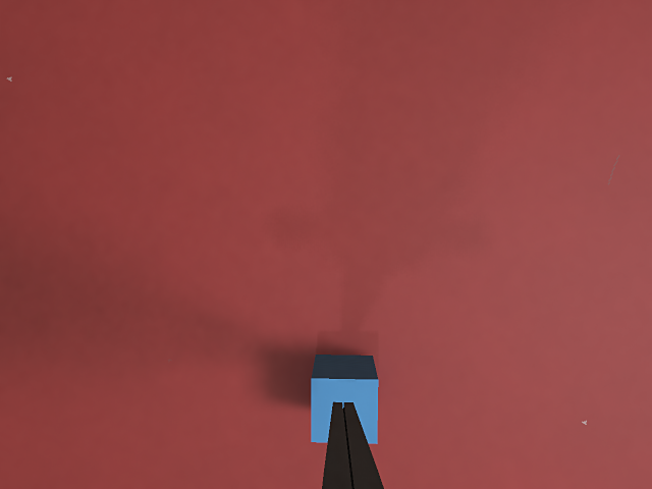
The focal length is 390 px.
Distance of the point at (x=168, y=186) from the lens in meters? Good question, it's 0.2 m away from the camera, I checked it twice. 0.2 m.
